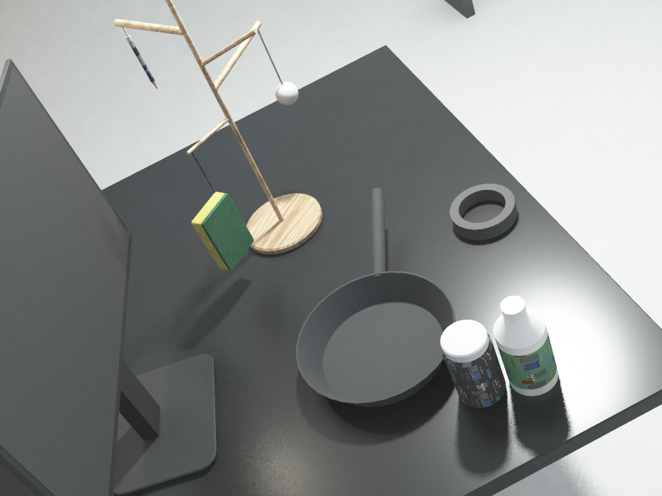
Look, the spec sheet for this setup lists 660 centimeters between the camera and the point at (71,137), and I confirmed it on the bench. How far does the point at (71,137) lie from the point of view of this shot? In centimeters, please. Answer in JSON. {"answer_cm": 660}
